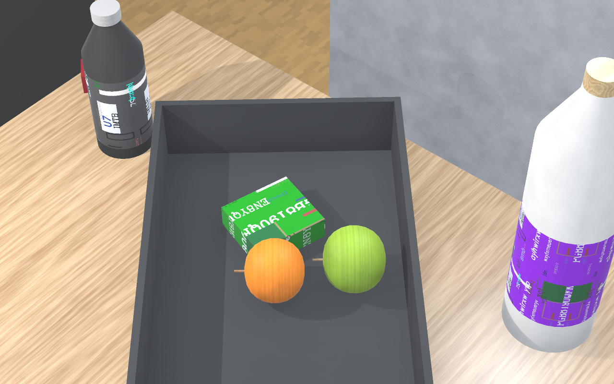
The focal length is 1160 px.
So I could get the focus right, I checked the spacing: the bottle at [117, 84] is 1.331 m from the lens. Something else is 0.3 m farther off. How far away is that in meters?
1.631 m

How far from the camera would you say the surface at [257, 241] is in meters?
1.279 m

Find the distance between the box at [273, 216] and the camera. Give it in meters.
1.304 m

